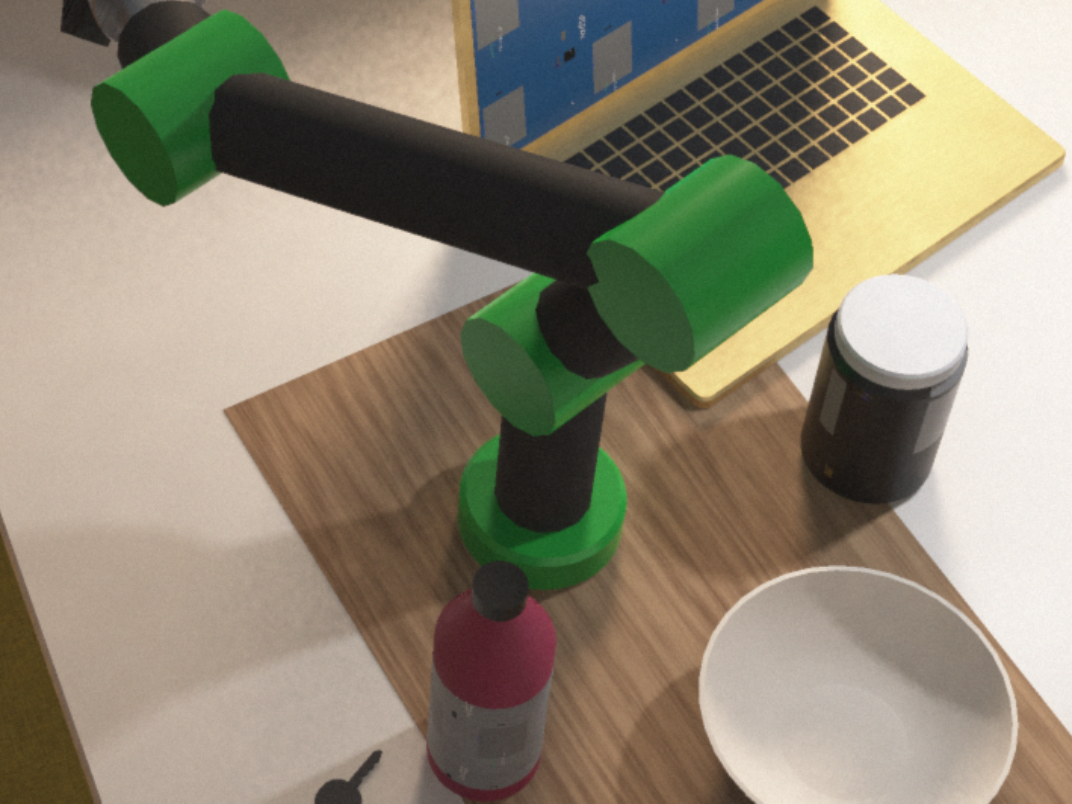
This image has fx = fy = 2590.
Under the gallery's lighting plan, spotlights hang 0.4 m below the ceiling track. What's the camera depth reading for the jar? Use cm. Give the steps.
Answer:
Real size ≈ 8.1 cm
Edges: (819, 367), (949, 410)
Size in pixels = √((949 - 819)² + (410 - 367)²) = 137 px
Depth = focal length × real size / size in pixels = 2590 × 8.1 / 137 = 153.1 cm
